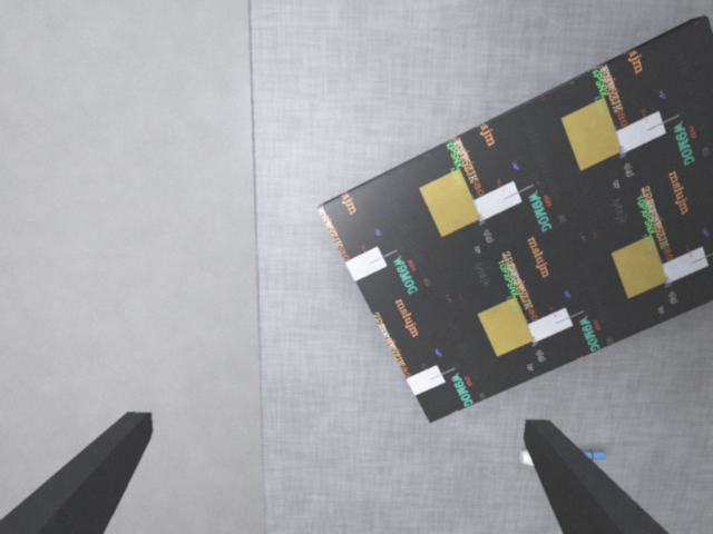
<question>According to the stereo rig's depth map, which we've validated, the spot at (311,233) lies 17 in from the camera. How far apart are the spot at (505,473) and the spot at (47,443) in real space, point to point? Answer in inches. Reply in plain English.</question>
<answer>Straight-line distance, the spot at (505,473) to the spot at (47,443): 60.5 in.</answer>
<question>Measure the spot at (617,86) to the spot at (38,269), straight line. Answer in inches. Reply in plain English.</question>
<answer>Straight-line distance, the spot at (617,86) to the spot at (38,269): 57.9 in.</answer>
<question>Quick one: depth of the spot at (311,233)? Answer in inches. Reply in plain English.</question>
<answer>In camera coordinates, the spot at (311,233) has a depth of 17 in.</answer>
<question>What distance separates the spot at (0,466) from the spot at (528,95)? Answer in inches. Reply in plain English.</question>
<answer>The spot at (0,466) and the spot at (528,95) are 72.3 in apart.</answer>
